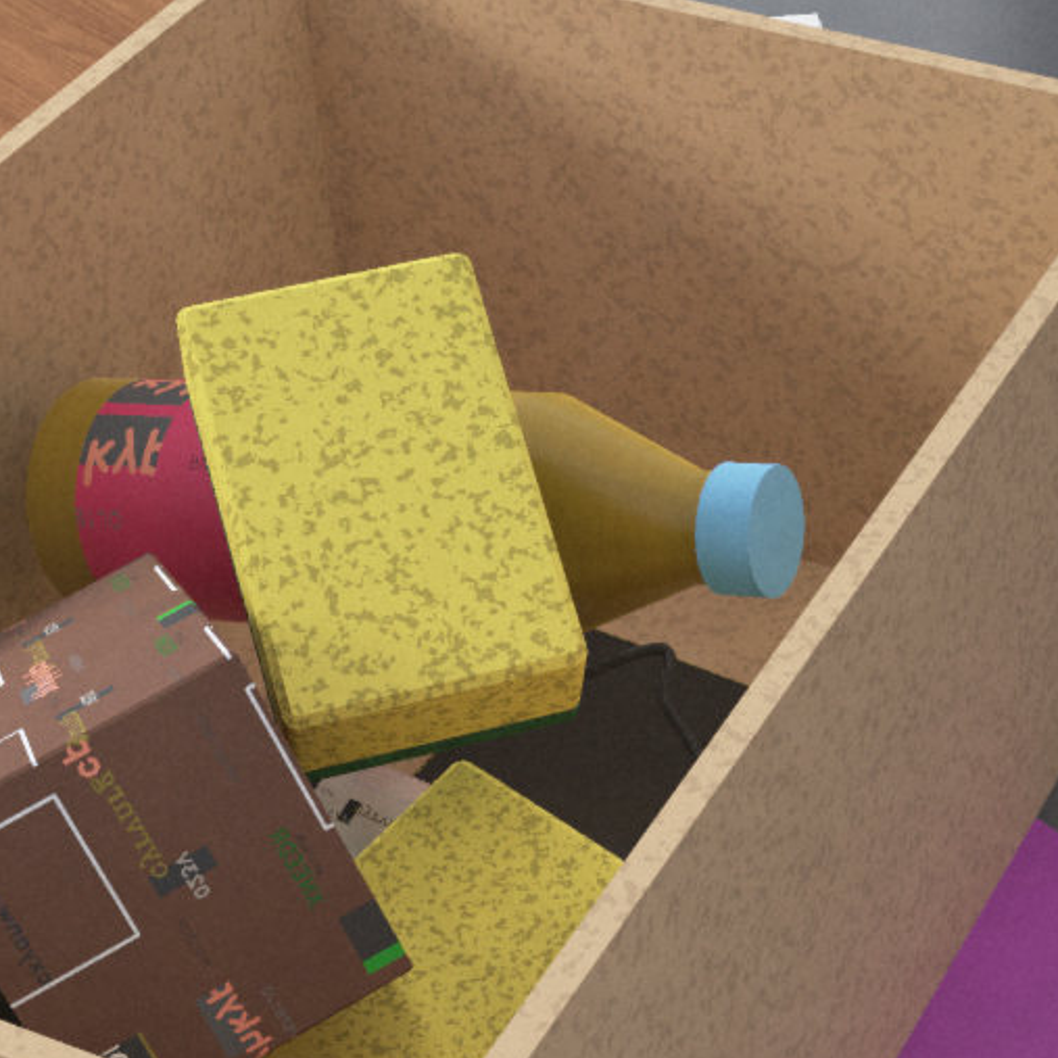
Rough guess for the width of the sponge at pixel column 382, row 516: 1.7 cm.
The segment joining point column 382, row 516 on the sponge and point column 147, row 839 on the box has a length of 9.8 cm.
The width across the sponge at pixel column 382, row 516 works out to 6.5 cm.
